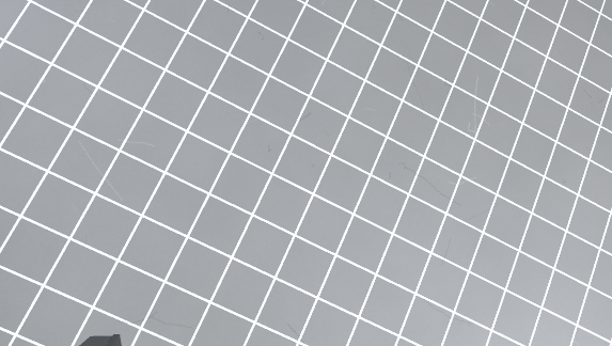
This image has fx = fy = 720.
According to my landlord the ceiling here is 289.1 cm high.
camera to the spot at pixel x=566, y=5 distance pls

approx. 28.8 cm

